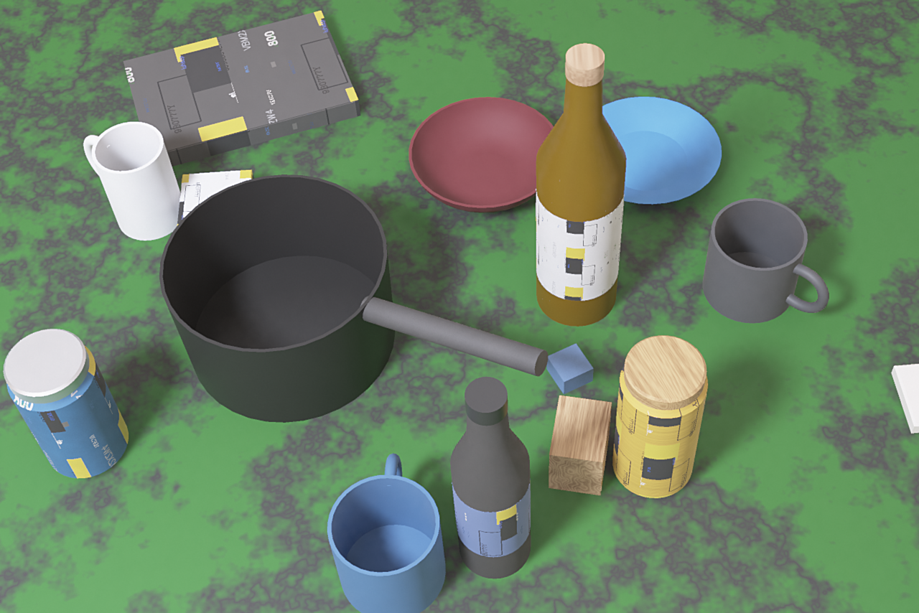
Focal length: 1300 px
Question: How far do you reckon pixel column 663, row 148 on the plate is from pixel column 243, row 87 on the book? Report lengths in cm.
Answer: 46 centimetres.

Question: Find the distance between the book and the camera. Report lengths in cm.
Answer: 140 centimetres.

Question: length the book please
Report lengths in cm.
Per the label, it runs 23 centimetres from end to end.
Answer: 23 centimetres.

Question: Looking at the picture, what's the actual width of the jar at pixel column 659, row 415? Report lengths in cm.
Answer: 7 centimetres.

